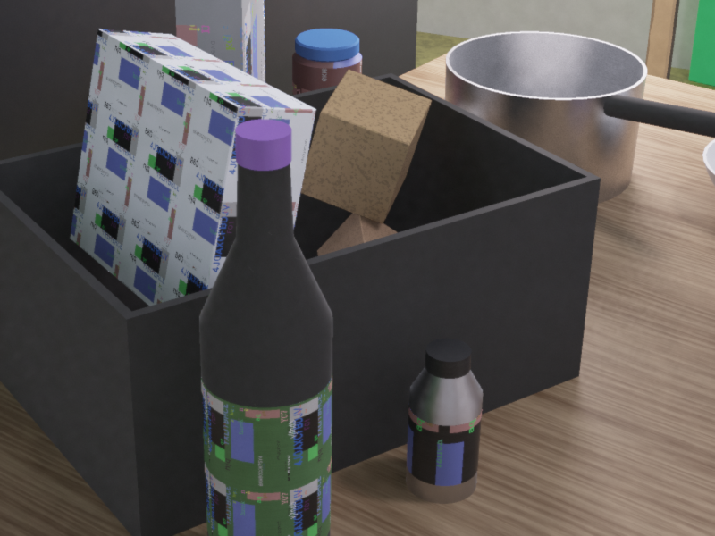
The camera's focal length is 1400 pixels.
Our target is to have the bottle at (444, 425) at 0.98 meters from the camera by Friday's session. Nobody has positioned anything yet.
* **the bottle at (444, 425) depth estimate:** 0.92 meters
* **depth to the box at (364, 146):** 1.04 meters
